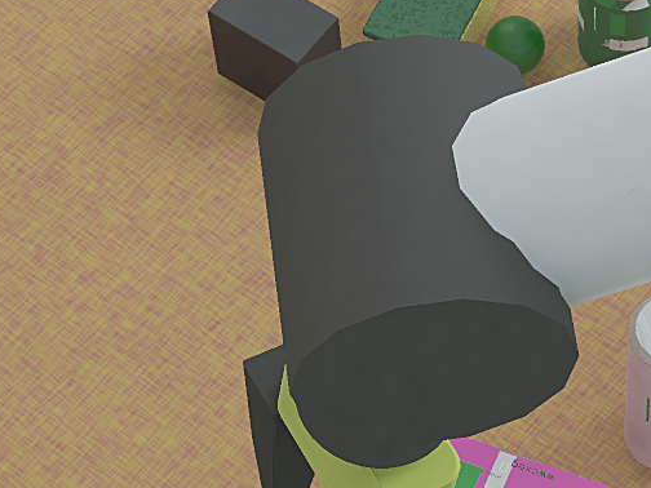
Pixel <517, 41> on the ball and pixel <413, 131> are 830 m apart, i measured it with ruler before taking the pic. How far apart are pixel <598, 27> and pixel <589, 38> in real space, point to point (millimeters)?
About 20 millimeters apart.
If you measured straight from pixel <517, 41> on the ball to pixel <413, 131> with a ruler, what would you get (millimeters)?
I think there's been a mix-up: it looks like 830 millimeters, not 830 m.
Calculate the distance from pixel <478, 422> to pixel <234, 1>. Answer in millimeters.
807 millimeters or so.
